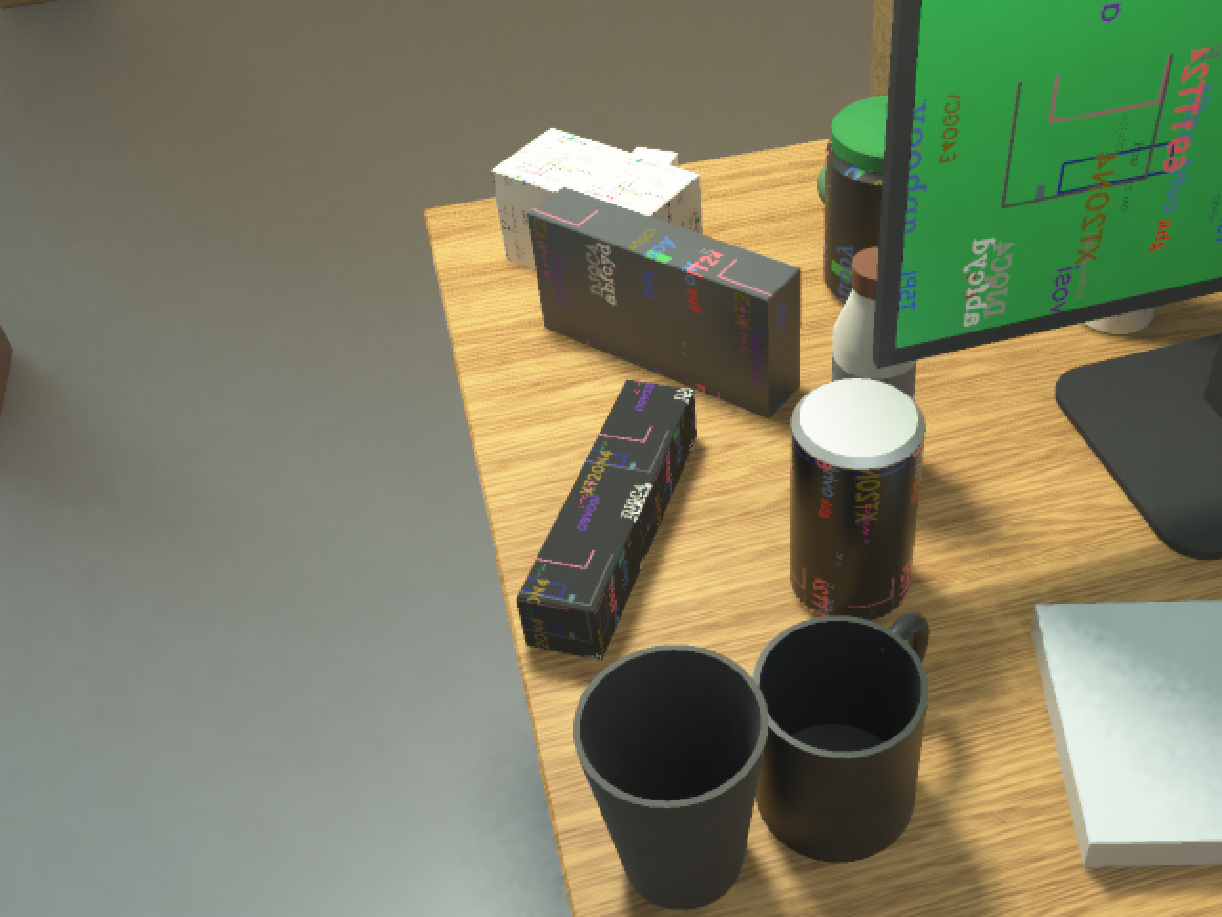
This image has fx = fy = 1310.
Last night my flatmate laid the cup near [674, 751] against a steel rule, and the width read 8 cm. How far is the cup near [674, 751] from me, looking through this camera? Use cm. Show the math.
Actual span ≈ 8.0 cm (as stated)
Opposite edges: (580, 758), (754, 791)
Span in the image = √((754 − 580)² + (791 − 758)²) = 177 px
Depth = focal length × actual span ÷ span in the image = 1310 × 8.0 ÷ 177 = 59.2 cm
